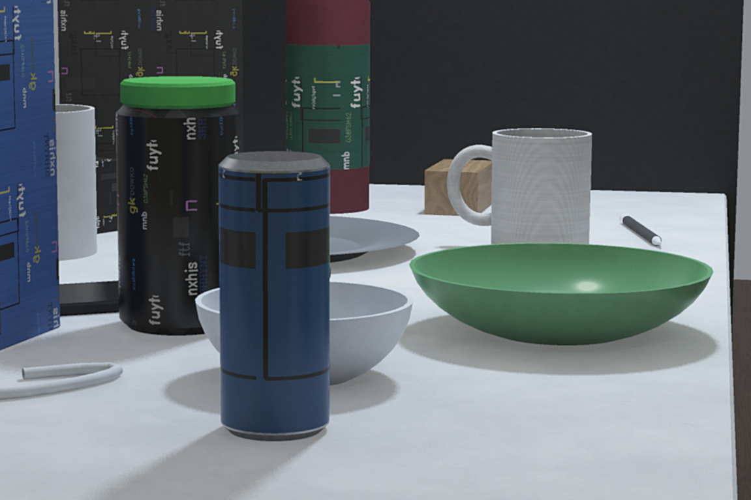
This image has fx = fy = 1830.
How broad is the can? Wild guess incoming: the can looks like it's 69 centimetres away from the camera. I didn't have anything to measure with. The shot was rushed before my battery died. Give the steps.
Depth ~ 87.2 cm
Opposite edges: (219, 296), (329, 296)
Apparent size = 329 - 219 = 110 px
Actual size = depth * apparent size / focal length = 87.2 * 110 / 1830 = 5.2 cm
